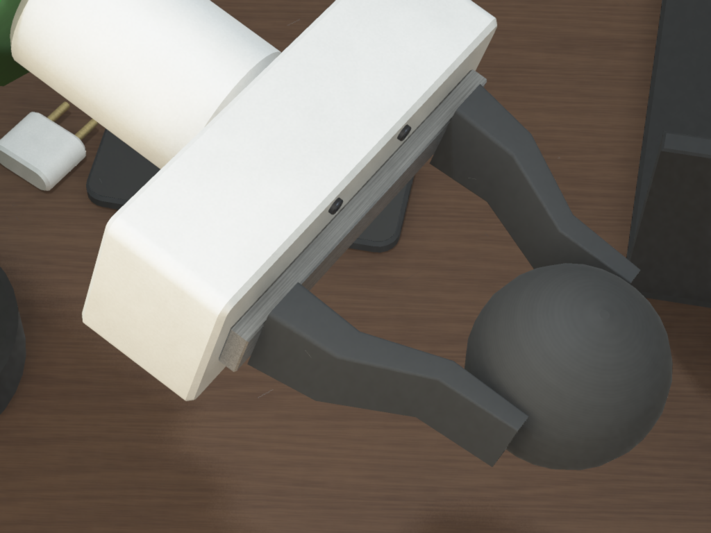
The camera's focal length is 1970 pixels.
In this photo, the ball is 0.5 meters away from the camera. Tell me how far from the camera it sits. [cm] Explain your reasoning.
Depth ≈ 50.0 cm, as given
There's nothing to calculate: the depth is 50.0 cm.
